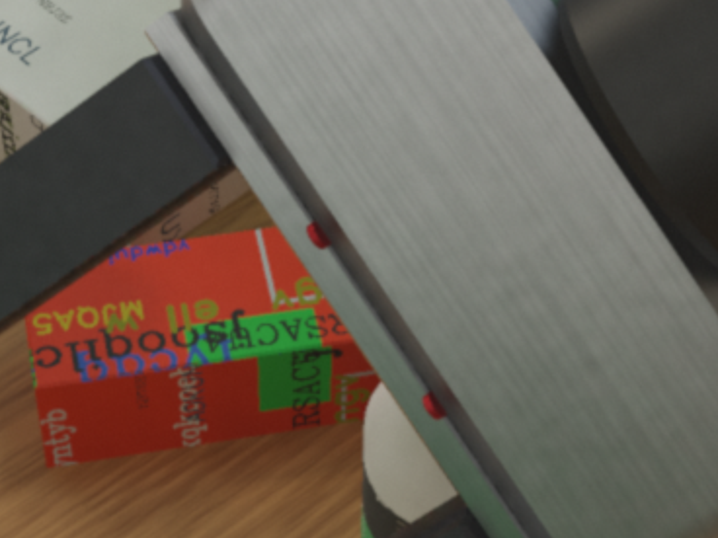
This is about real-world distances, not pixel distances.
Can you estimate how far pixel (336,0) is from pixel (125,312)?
11.5 in.
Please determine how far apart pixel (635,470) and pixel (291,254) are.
11.9 in.
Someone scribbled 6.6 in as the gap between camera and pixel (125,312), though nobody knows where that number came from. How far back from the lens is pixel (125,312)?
24.9 in.
